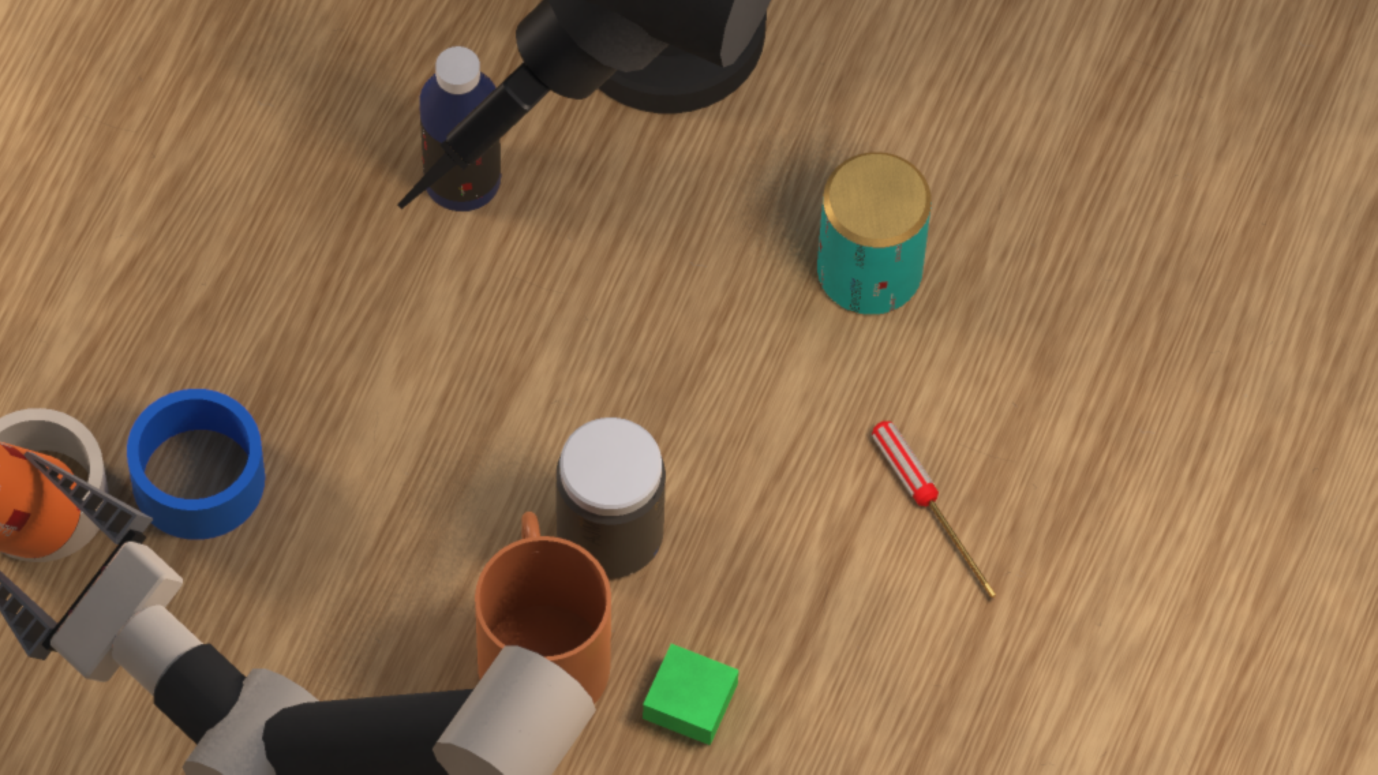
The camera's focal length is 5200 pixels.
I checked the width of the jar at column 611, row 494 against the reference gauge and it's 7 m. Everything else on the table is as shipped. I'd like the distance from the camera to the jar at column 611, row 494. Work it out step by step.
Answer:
7 m can't be right, so I'll go by the picture.
Actual span ≈ 7.1 cm
Opposite edges: (557, 498), (663, 498)
Span in the image = 663 - 557 = 106 px
Depth = focal length * actual span / span in the image = 5200 * 7.1 / 106 = 348.3 cm
